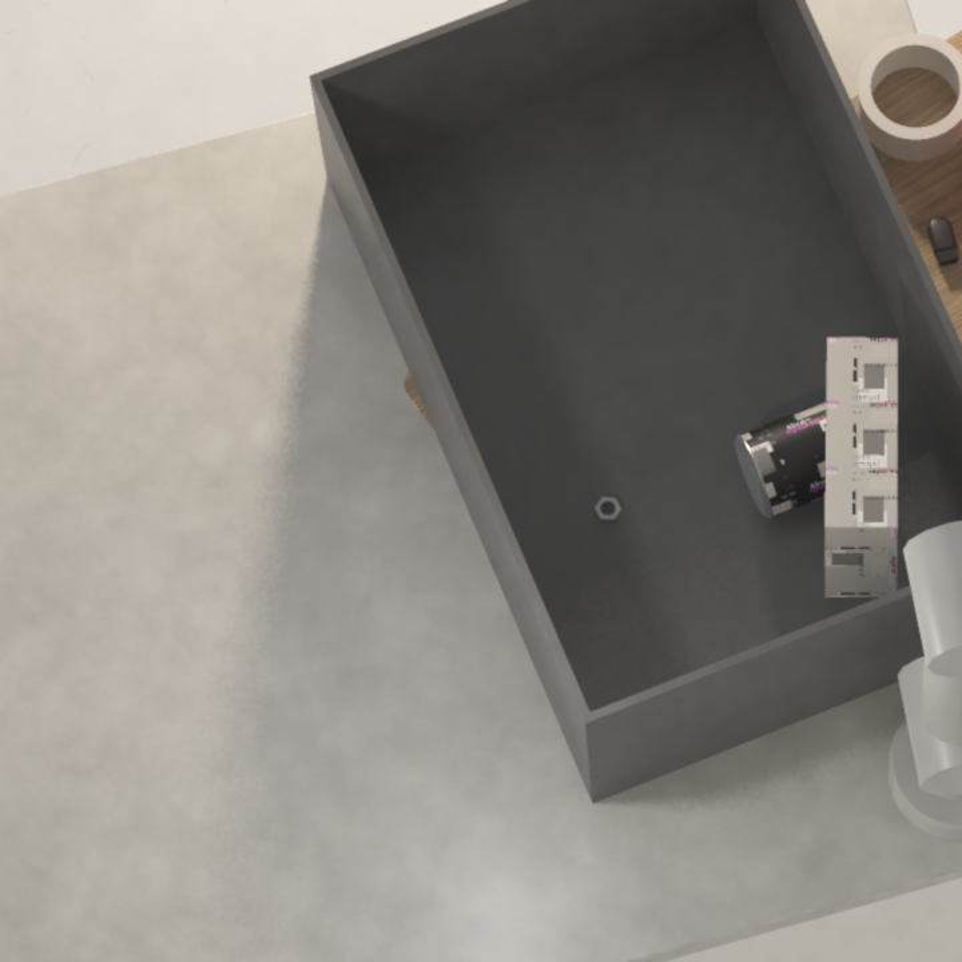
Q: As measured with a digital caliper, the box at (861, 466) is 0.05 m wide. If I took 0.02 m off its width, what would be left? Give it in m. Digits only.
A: 0.03
